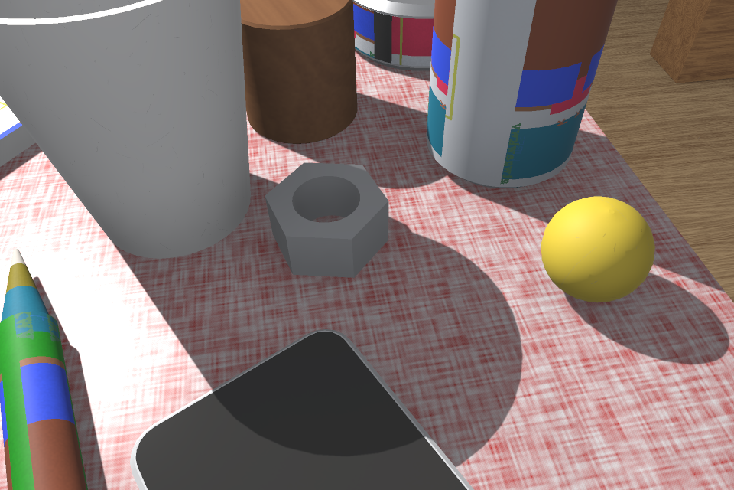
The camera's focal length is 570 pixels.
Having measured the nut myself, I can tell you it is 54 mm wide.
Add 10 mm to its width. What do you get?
64 mm.
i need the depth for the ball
Approx. 221 mm.
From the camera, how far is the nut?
Approx. 283 mm.
